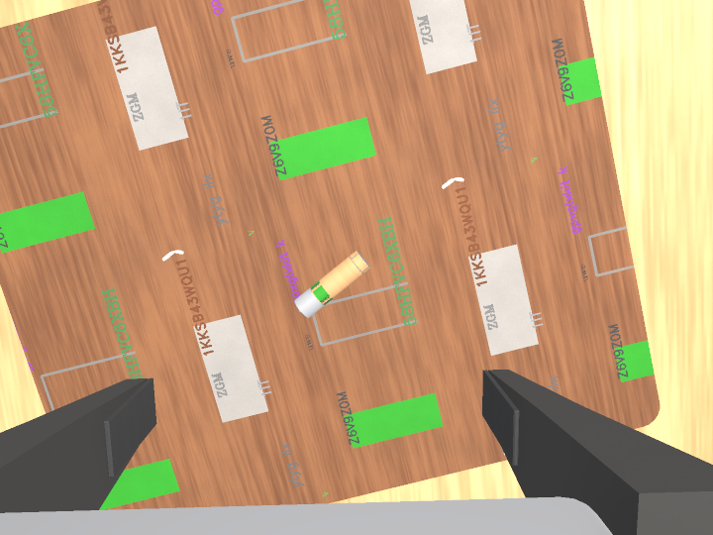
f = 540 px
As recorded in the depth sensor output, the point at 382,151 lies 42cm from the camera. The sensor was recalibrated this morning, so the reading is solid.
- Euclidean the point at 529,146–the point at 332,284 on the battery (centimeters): 18.9
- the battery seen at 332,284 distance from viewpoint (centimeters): 41.5
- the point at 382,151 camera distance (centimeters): 42
